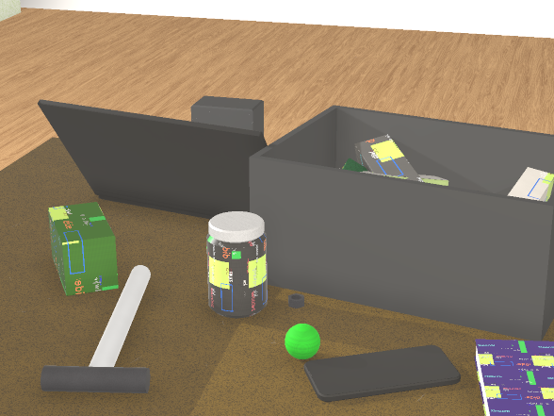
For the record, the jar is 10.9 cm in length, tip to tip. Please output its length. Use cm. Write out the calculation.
True size = 10.9 cm (as stated)
No estimate is needed, so the answer is 10.9 cm.
